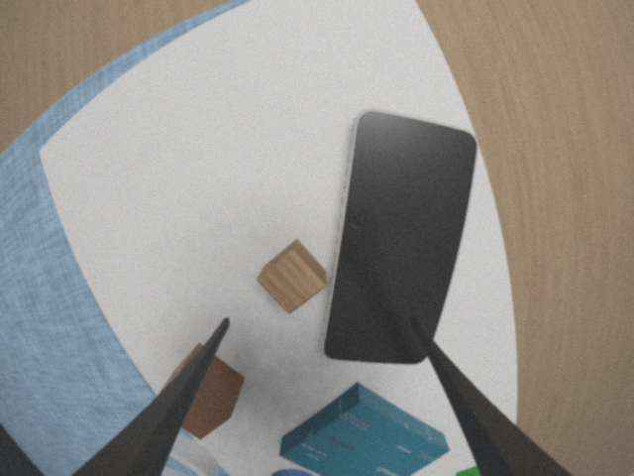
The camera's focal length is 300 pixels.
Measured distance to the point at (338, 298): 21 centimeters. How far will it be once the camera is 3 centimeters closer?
18 centimeters.
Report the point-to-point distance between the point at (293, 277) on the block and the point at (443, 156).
12.7 centimeters.
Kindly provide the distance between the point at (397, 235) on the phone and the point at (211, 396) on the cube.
18.2 centimeters.
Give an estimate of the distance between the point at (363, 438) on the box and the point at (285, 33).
33.3 centimeters.
